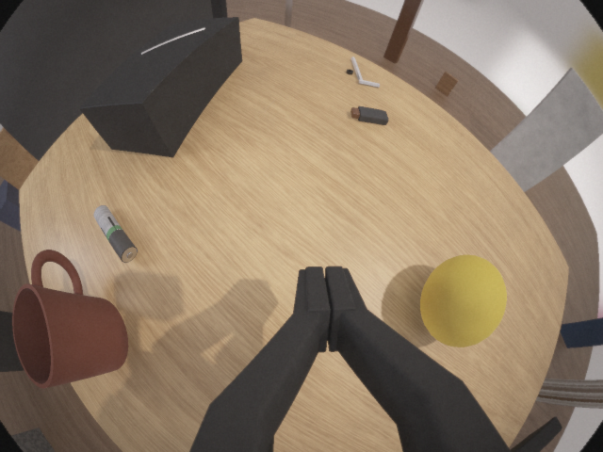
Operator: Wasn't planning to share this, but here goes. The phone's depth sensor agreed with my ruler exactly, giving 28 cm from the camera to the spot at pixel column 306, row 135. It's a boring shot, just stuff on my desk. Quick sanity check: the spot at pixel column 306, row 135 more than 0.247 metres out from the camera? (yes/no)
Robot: yes
